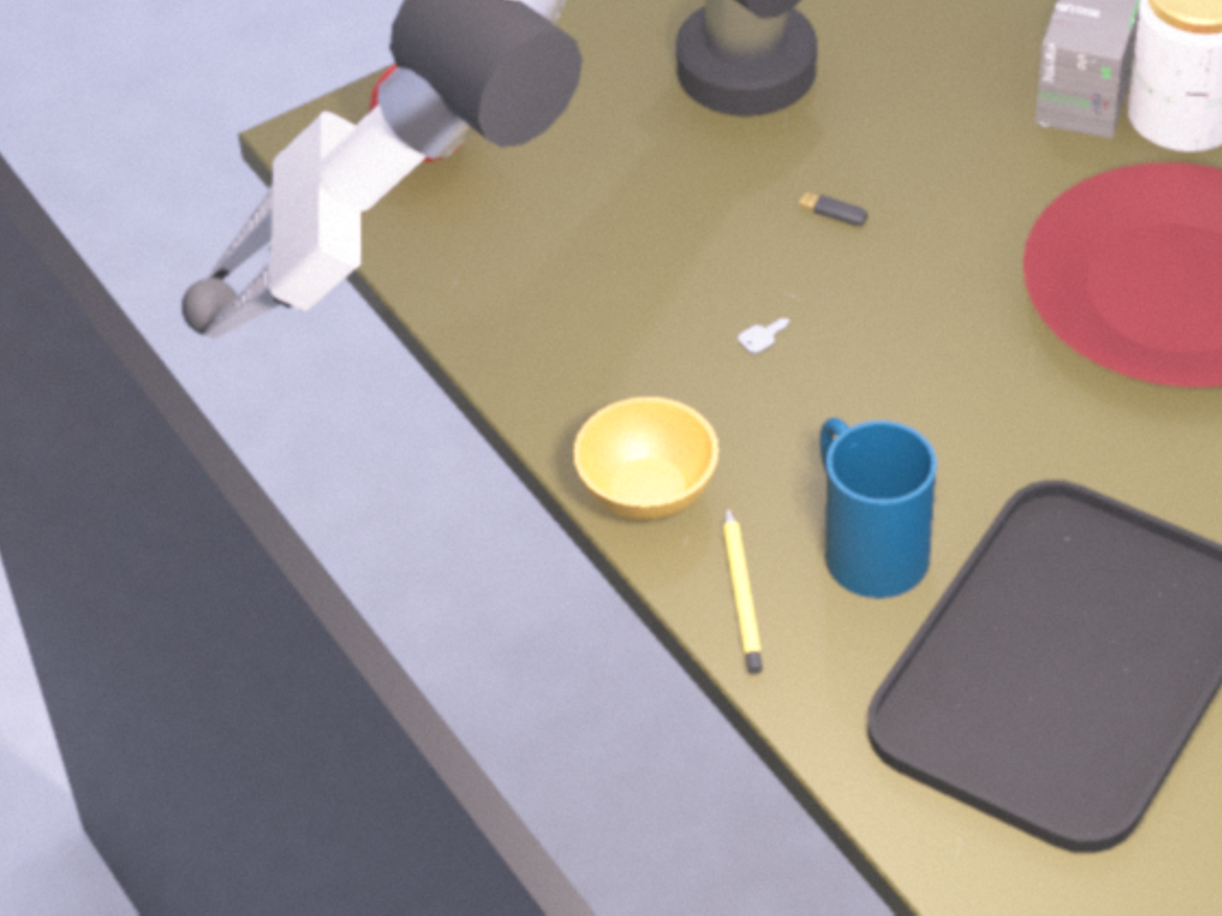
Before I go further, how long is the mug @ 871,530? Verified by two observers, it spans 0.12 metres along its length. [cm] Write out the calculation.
True size ≈ 12.0 cm, as given
No estimate is needed, so the answer is 12.0 cm.
